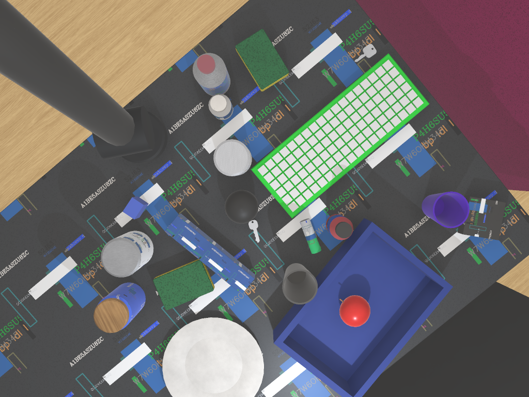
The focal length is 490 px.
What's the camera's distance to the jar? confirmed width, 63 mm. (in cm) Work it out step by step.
Actual span = 6.3 cm (given)
Endpoints: (107, 295), (131, 319)
Apparent span = √((131 - 107)² + (319 - 295)²) = 34 px
Distance = focal length × actual span / apparent span = 490 × 6.3 / 34 = 90.8 cm
